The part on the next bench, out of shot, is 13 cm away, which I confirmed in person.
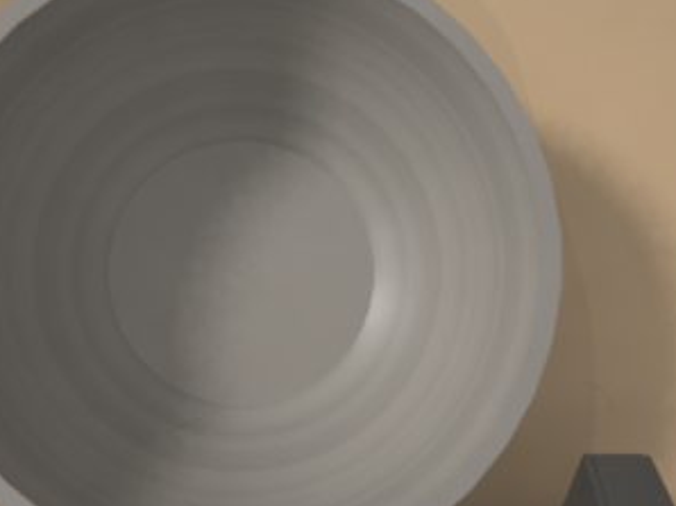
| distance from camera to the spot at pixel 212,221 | 12.5 cm |
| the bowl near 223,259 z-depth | 12.5 cm |
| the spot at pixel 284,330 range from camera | 12.4 cm |
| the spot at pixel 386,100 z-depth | 11.8 cm |
